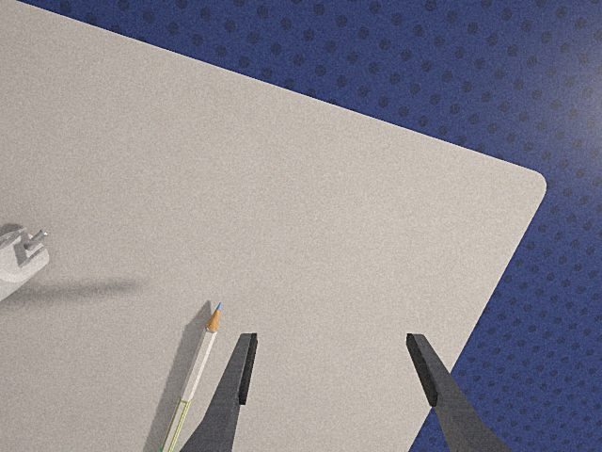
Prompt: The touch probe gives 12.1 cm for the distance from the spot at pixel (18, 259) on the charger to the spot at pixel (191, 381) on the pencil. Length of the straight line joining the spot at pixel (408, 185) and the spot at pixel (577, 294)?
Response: 13.8 cm

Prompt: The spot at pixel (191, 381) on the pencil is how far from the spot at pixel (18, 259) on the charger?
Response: 12.1 cm

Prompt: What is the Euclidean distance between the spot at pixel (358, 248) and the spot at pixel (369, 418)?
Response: 13.2 cm

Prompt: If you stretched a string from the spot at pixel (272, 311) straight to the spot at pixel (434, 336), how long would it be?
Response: 10.7 cm

